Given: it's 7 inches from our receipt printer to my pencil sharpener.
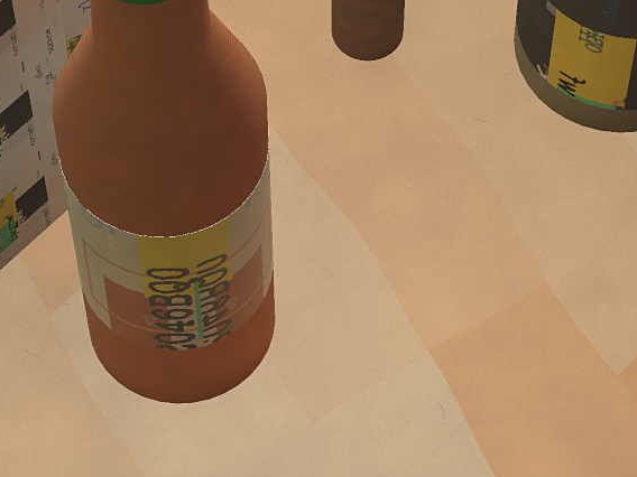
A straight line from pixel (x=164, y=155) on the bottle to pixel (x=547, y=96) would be 8.4 inches long.
